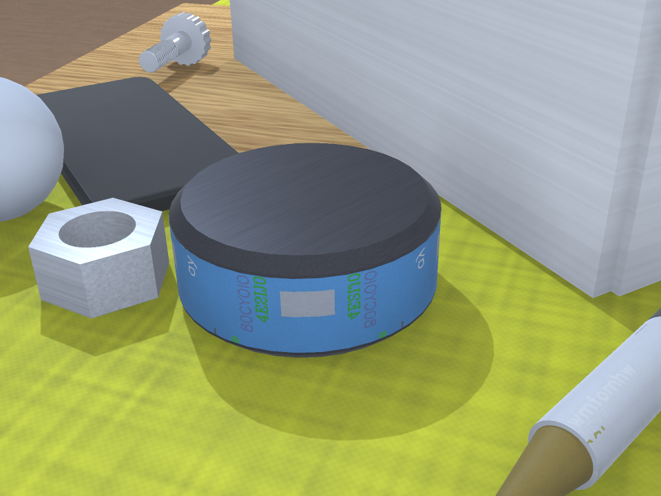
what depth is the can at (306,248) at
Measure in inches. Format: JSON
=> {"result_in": 8.7}
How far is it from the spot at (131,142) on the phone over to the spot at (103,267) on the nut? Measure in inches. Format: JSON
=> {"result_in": 4.5}
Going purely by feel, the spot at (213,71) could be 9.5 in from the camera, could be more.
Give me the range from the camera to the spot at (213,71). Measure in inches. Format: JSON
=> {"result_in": 18}
